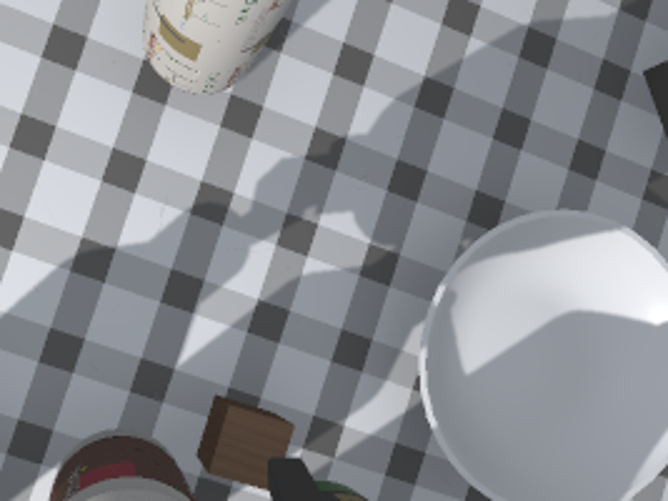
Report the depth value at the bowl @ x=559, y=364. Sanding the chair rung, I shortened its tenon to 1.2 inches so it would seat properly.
12.6 inches.
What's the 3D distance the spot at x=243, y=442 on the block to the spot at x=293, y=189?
4.7 inches.
